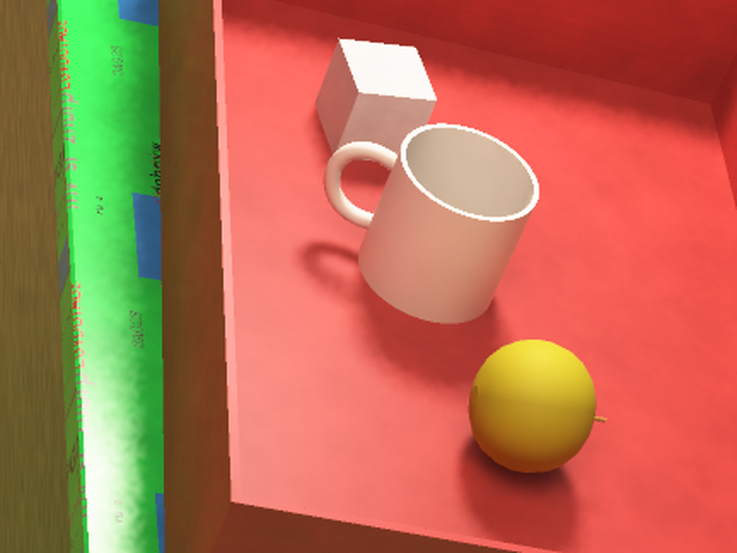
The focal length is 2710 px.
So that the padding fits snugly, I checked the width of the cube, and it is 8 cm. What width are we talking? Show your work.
True span ≈ 8.0 cm (as stated)
No estimate is needed, so the answer is 8.0 cm.
